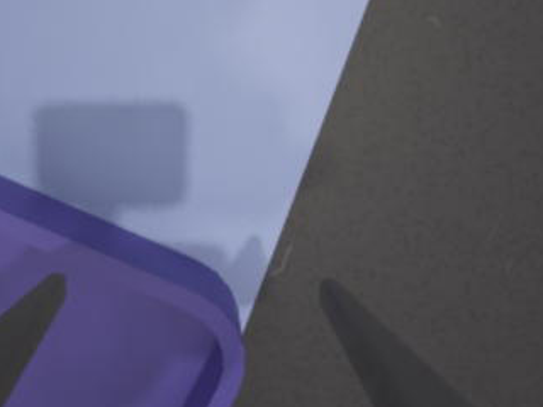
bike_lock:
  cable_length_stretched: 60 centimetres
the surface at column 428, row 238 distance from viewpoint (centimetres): 20
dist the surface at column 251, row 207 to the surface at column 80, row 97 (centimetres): 8
